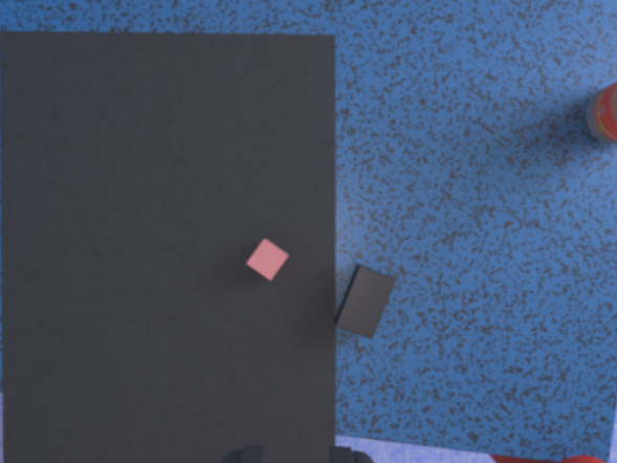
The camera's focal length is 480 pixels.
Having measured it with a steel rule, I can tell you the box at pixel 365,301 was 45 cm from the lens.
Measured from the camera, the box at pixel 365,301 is 45 cm away.
